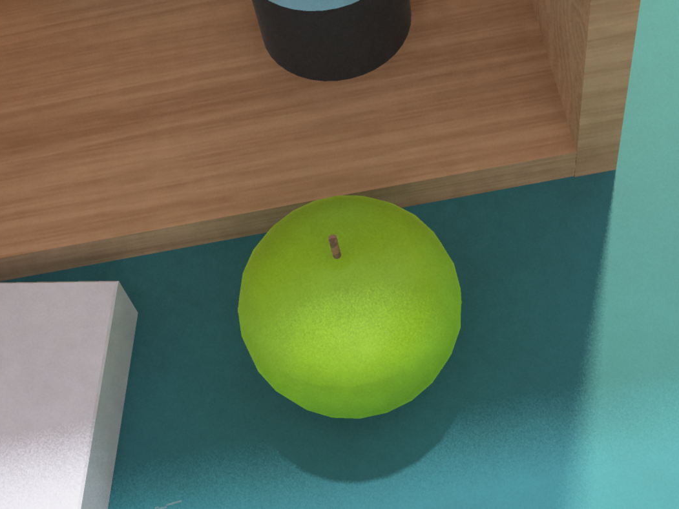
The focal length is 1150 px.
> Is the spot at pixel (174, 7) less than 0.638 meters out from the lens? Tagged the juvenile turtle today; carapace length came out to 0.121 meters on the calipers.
Yep
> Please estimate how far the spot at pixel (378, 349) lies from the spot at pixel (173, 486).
About 0.095 meters
